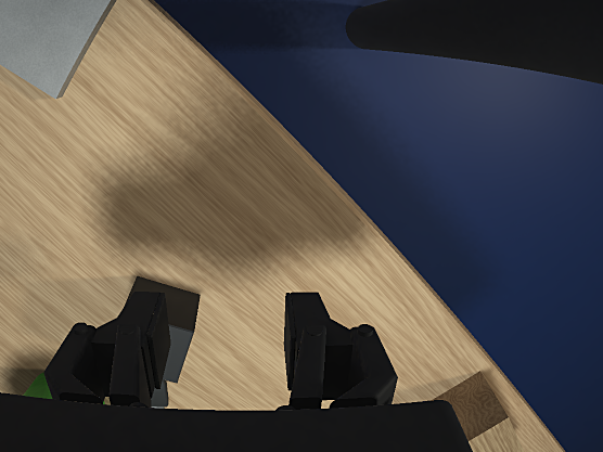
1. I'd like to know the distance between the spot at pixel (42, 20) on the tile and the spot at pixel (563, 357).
about 1606 millimeters
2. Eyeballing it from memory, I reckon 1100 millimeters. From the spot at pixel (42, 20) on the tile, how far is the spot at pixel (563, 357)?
about 1606 millimeters
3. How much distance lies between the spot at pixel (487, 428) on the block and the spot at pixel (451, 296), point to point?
about 976 millimeters
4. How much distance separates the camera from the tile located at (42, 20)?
about 163 millimeters
